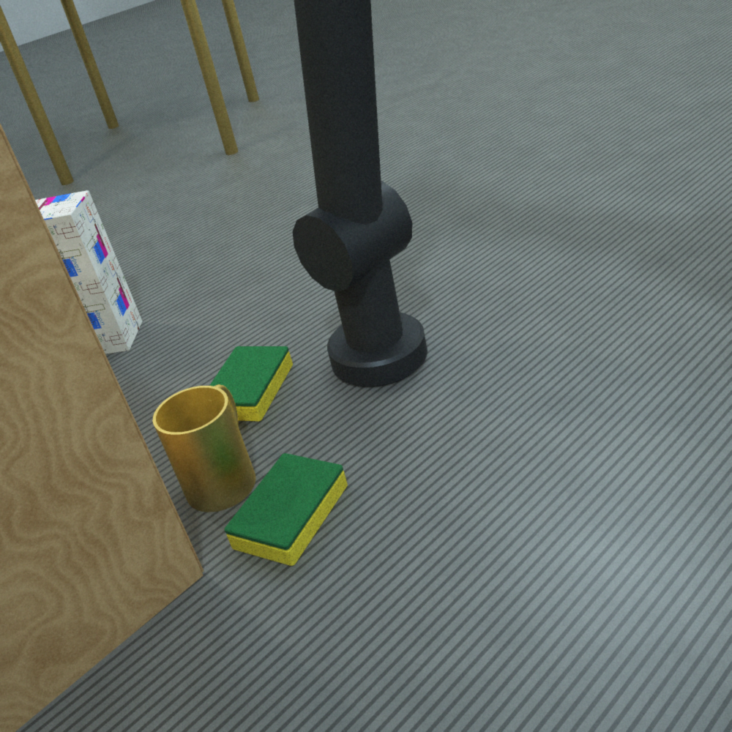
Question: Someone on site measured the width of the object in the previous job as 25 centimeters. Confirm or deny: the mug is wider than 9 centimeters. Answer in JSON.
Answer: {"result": false}

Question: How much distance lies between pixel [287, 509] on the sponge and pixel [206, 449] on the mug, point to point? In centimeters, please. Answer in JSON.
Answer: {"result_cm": 9.6}

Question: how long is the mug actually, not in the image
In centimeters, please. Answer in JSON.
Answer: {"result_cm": 12.7}

